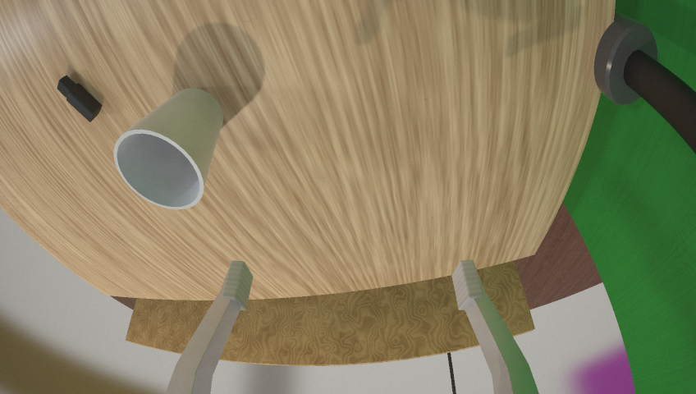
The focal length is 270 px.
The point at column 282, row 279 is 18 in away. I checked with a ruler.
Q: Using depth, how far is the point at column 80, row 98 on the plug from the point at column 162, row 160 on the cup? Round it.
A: ~5 in
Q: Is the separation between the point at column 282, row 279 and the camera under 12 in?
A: nope
